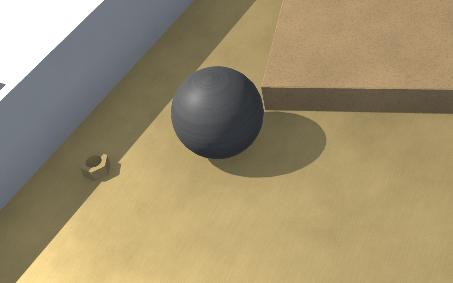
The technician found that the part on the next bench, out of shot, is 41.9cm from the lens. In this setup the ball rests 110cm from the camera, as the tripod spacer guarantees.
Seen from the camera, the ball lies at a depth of 110cm.
